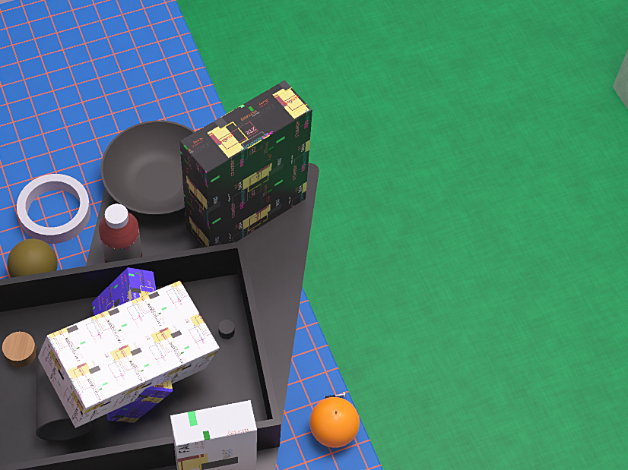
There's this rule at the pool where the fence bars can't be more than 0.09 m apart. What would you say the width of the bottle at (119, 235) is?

About 0.05 m.

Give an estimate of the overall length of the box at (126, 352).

About 0.2 m.

